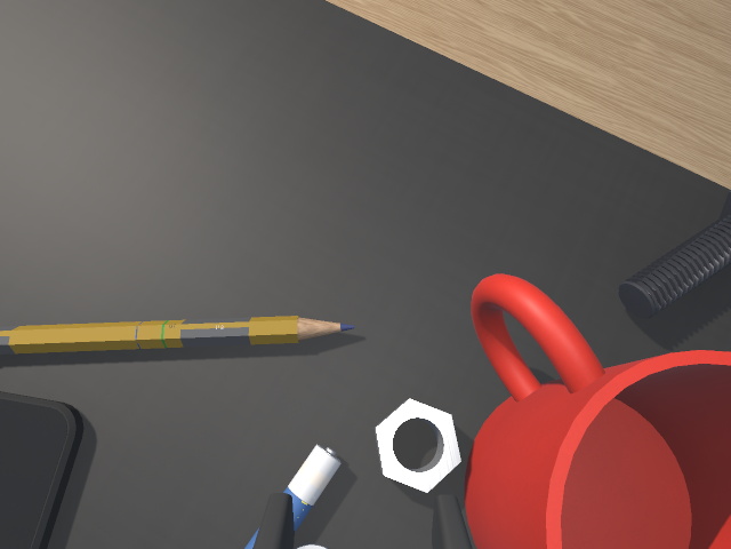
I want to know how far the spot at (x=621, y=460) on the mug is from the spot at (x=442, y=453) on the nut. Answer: My estimate is 6.4 centimeters.
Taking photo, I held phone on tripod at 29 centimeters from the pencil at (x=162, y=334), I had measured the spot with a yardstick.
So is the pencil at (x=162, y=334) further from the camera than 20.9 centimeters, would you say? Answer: yes
